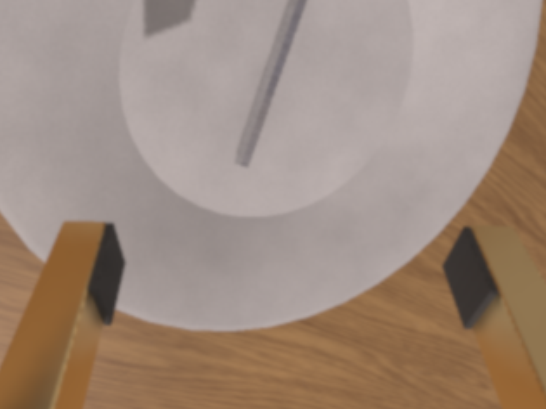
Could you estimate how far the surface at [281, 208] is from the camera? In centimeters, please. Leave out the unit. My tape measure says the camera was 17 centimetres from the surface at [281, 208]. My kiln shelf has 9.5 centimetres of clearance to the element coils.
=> 17
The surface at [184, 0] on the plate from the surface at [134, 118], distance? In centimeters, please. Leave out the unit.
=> 3.7
